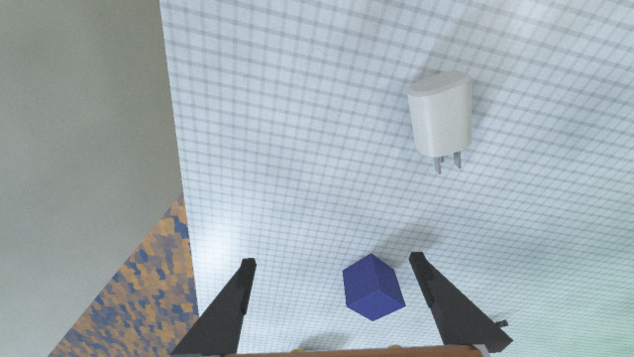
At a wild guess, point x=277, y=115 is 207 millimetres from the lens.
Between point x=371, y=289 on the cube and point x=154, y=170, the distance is 753 millimetres.
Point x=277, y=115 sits 155 millimetres from the camera.
